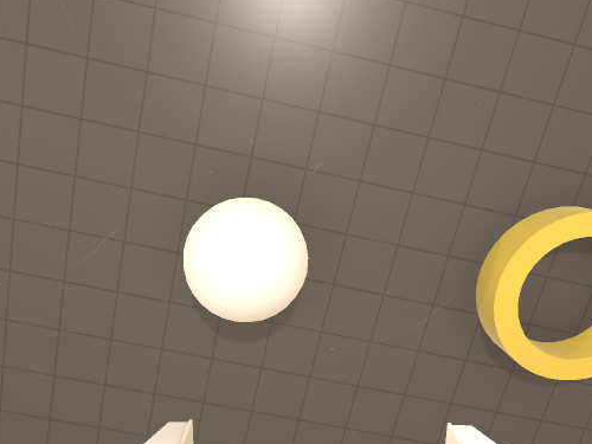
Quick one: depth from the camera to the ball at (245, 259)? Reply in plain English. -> The ball at (245, 259) sits about 20.3 cm away.
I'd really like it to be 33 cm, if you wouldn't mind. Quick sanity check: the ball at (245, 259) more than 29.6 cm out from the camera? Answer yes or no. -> No.
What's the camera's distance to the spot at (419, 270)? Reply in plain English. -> 27.6 cm, roughly.
